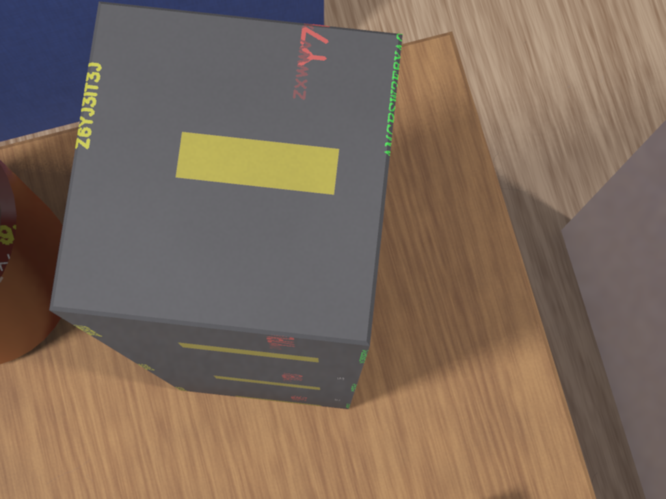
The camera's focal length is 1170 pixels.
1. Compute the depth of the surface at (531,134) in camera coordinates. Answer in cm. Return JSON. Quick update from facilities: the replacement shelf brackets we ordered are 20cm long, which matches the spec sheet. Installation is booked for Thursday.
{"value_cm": 116}
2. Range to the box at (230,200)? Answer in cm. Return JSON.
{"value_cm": 23.9}
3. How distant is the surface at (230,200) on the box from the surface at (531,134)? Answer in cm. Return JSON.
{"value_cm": 95.3}
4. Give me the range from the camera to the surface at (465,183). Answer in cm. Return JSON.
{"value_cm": 46.4}
